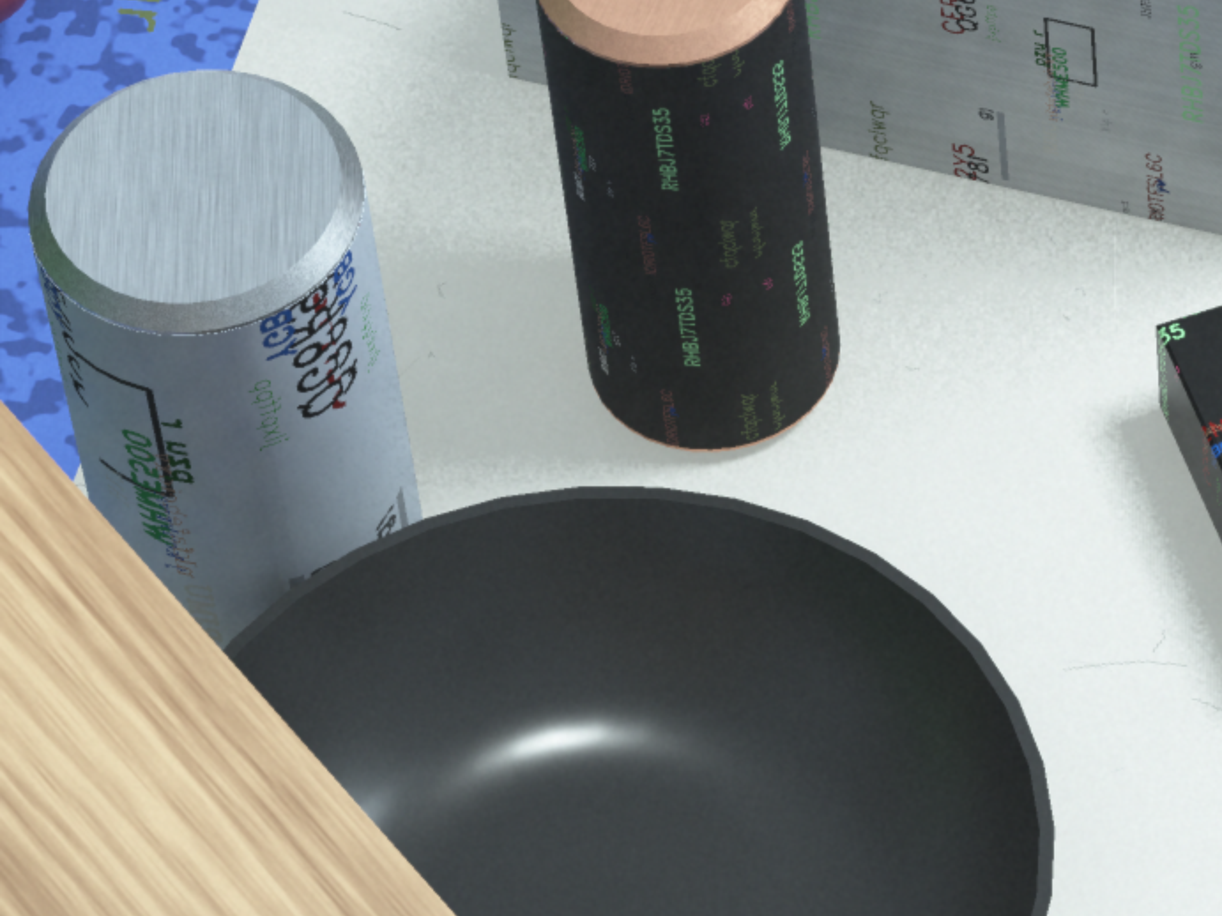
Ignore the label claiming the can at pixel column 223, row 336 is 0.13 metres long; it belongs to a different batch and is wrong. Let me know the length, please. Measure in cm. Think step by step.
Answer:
Depth ~ 171.8 cm
Opposite edges: (167, 75), (283, 593)
Size in pixels = sqrt((283 - 167)**2 + (593 - 75)**2) = 531 px
Focal length ~ 8620 px
Actual size = depth * size in pixels / focal length = 171.8 * 531 / 8620 = 10.6 cm
